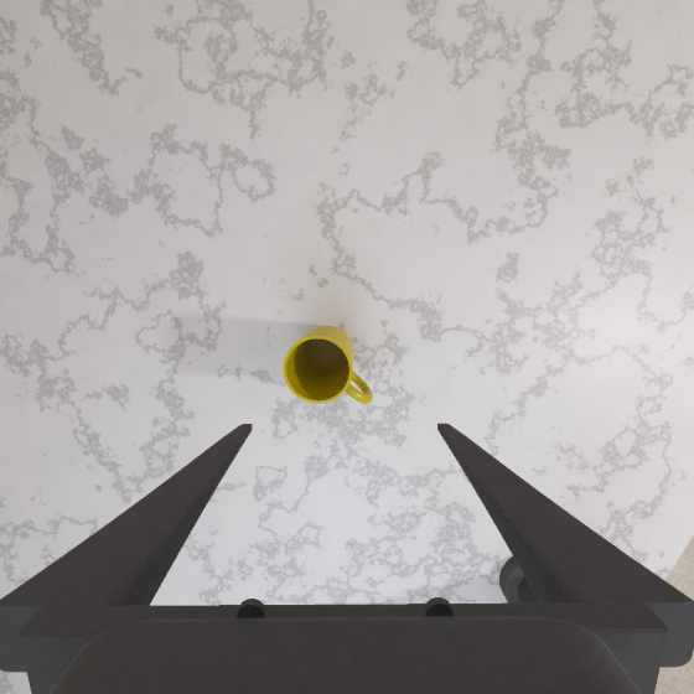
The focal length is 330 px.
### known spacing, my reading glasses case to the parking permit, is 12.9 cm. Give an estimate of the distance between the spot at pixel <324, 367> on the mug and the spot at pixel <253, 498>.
It comes to 21.2 cm.

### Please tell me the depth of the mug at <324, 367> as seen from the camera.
The mug at <324, 367> sits about 42.4 cm away.

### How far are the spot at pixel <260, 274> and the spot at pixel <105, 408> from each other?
Straight line: 27.9 cm.

